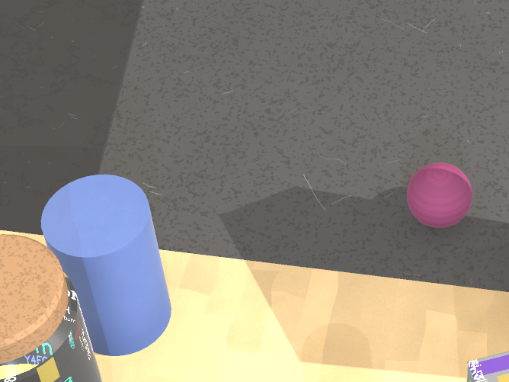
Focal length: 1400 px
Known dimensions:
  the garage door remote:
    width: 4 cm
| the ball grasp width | 3.6 cm |
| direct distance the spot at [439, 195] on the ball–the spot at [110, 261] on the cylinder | 18.7 cm |
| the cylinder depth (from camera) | 68 cm |
